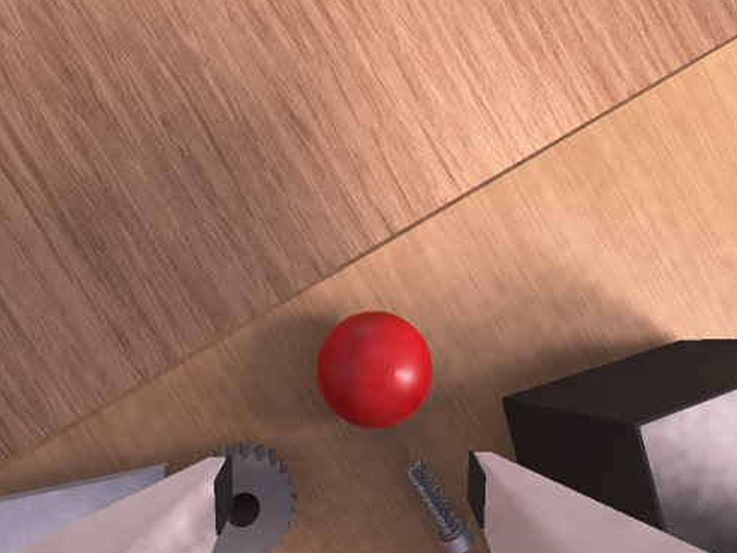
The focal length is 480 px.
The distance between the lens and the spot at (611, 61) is 1241 mm.
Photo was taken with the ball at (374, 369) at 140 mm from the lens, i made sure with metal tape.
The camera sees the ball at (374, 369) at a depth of 140 mm.
